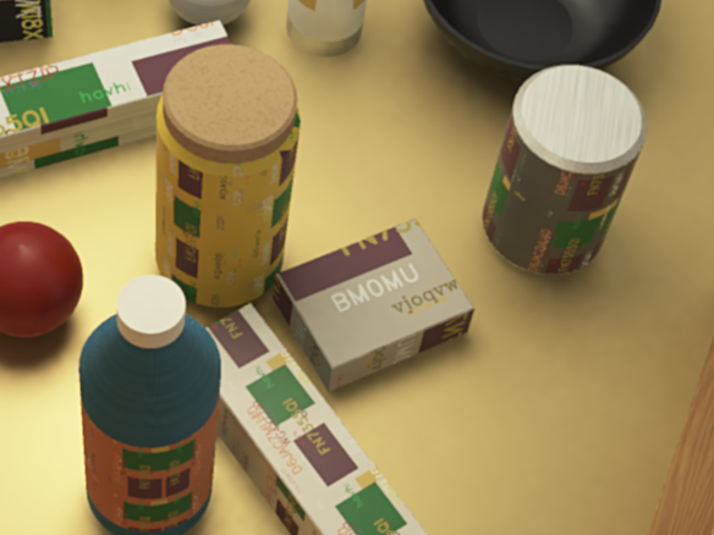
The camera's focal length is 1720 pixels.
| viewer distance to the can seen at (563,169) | 918 millimetres |
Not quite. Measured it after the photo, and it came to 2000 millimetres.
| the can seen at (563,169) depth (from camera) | 2000 millimetres |
